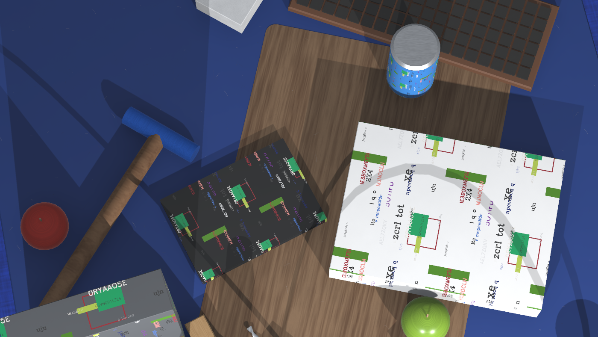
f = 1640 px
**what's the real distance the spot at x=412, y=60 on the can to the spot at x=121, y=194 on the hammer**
My estimate is 0.43 m.

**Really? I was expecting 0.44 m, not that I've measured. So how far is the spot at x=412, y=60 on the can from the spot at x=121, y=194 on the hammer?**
Approximately 0.43 m.

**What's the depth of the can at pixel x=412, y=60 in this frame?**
It's roughly 2.16 m from the lens.

